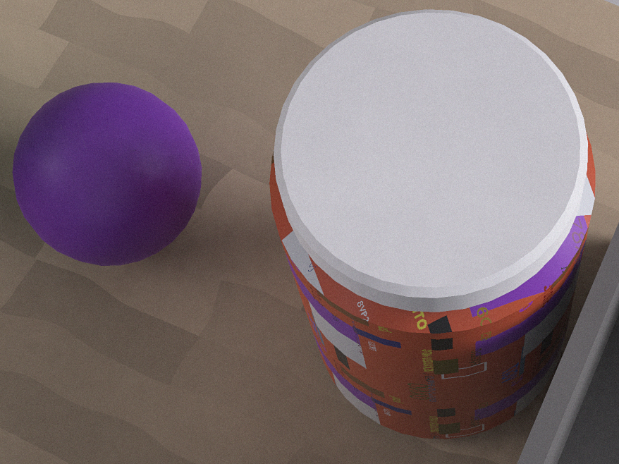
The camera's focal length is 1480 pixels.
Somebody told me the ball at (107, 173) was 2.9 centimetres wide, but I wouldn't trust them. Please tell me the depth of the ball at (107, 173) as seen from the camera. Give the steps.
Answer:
Actual size ~ 5.8 cm
Edge pixels: (13, 174), (201, 174)
Size in the image = 201 - 13 = 188 px
Distance = focal length * actual size / size in the image = 1480 * 5.8 / 188 = 45.7 cm
